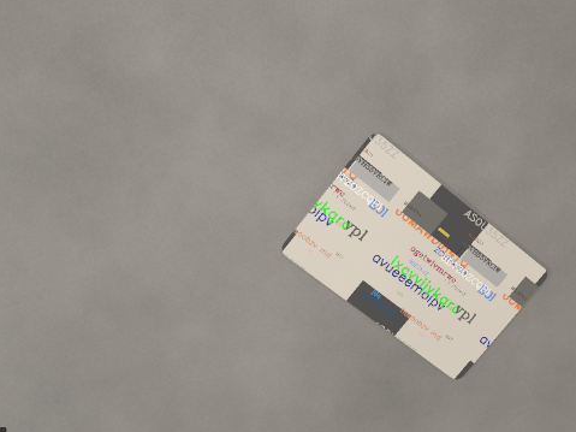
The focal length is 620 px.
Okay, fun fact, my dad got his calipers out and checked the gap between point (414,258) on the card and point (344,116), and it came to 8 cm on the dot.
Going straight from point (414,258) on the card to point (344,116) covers 8 cm.
